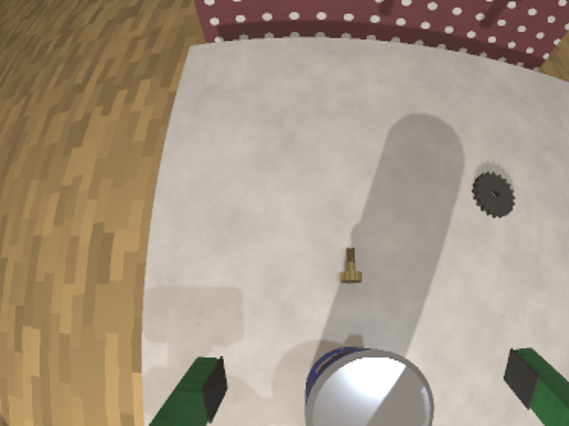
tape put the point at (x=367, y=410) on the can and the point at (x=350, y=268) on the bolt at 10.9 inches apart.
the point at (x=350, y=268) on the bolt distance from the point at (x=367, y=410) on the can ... 10.9 inches.
